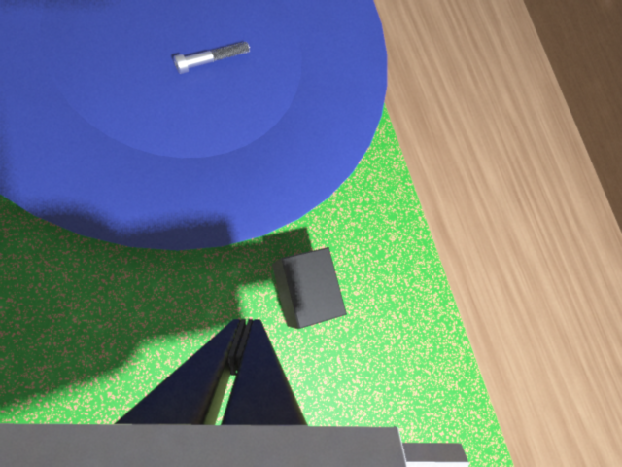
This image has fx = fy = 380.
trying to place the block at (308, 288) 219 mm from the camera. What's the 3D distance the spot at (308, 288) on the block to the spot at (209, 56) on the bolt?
139 mm.
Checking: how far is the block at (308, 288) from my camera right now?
185 mm.
